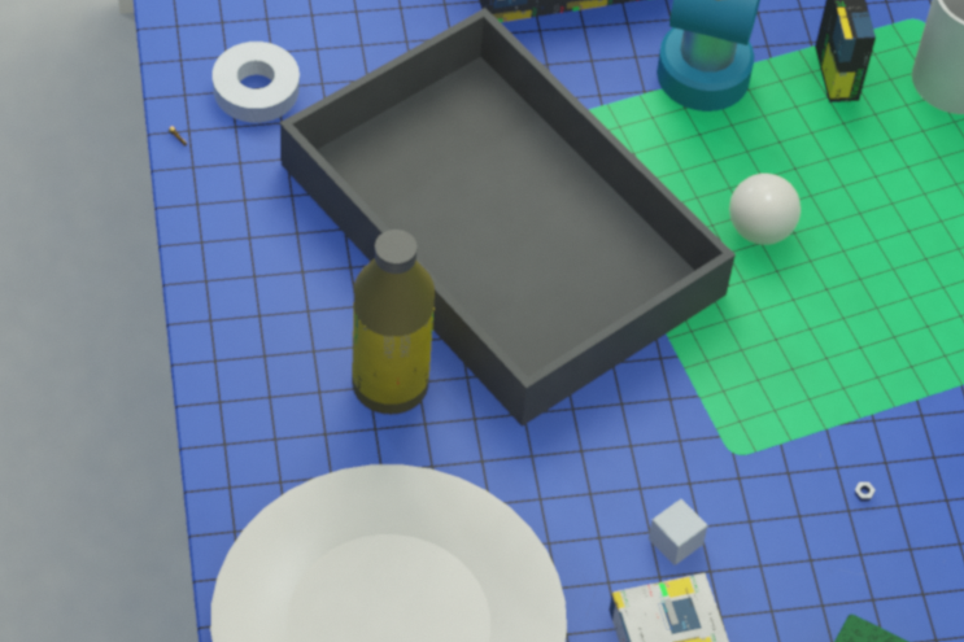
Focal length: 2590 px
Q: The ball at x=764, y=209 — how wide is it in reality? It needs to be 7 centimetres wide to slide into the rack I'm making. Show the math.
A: Distance from the camera: about 206.1 cm
Opposite edges: (729, 209), (799, 209)
Apparent size = 799 - 729 = 70 px
True size = distance from the camera * apparent size / focal length = 206.1 * 70 / 2590 = 5.6 cm
